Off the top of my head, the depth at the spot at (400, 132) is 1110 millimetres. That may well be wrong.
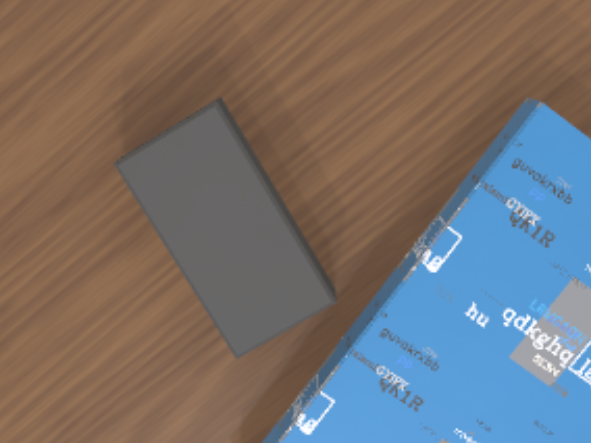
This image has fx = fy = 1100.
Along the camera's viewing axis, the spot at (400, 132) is 434 millimetres out.
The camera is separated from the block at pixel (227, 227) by 414 millimetres.
